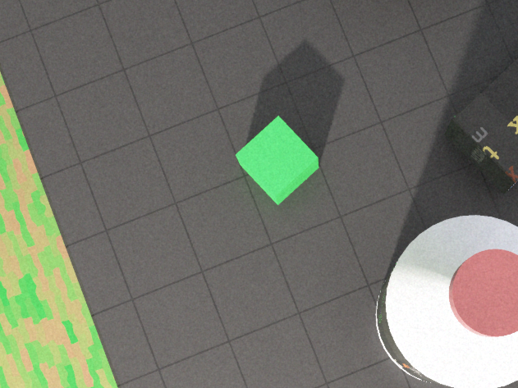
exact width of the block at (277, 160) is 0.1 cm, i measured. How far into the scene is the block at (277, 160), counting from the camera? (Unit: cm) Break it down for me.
0.1 cm can't be right, so I'll go by the picture.
Physical span: about 3.0 cm
Edge pixels: (255, 181), (300, 139)
Span in the image = sqrt((300 - 255)^2 + (181 - 139)^2) = 62 px
Focal length: about 1120 px
Distance from the camera = focal length * physical span / span in the image = 1120 * 3.0 / 62 = 54.2 cm
